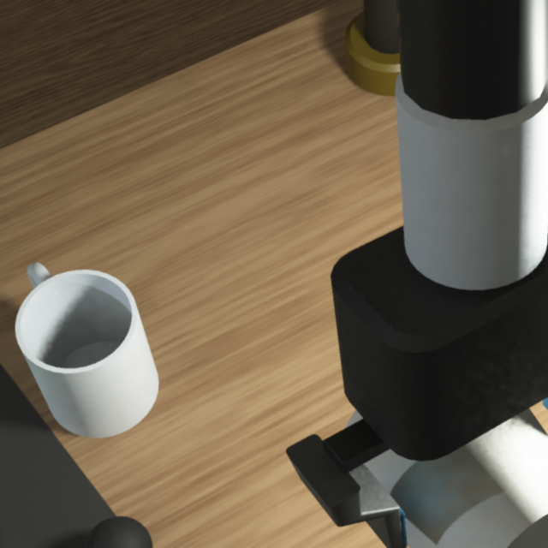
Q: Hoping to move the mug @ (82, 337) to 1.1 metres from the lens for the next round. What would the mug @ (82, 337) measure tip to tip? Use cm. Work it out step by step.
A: Distance: about 80.8 cm
Edges: (61, 274), (111, 435)
Size in the image = sqrt((111 - 61)^2 + (435 - 274)^2) = 169 px
Focal length: about 1290 px
True size = distance * size in the image / focal length = 80.8 * 169 / 1290 = 10.6 cm
